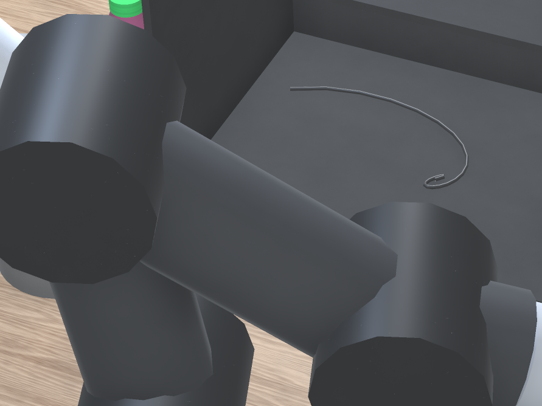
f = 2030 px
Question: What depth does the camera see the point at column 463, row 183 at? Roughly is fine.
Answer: About 1.6 metres.

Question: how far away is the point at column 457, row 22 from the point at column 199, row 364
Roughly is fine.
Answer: Around 0.3 metres.

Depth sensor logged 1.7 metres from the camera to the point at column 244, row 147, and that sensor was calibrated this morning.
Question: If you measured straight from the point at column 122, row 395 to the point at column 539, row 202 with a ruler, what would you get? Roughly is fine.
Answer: Straight line: 0.5 metres.

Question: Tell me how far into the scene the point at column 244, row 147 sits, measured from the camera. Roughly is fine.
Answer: 1.7 metres.

